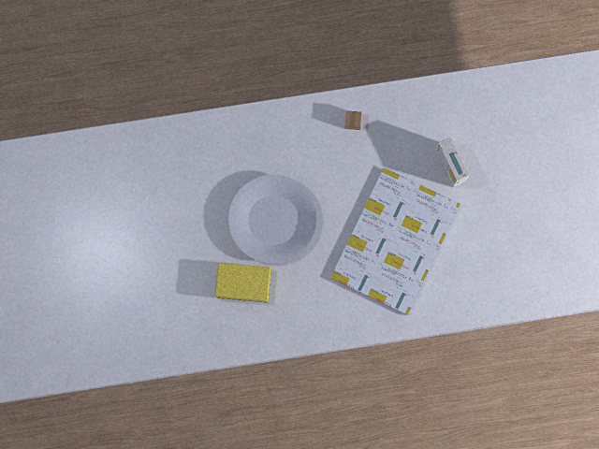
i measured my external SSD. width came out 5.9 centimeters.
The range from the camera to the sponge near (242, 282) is 248 centimeters.
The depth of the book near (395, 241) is 251 centimeters.
